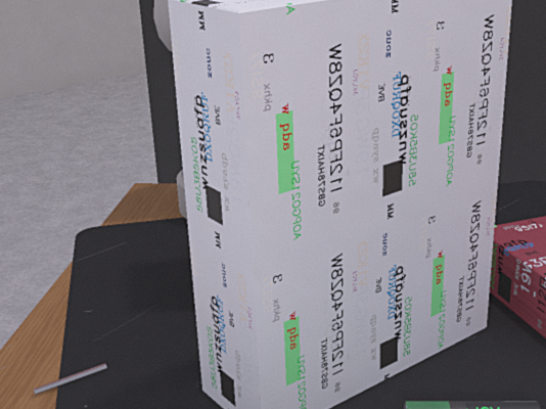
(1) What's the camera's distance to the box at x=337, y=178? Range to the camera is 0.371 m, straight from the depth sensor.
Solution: 0.371 m
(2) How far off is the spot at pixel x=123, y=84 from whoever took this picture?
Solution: 3.786 m
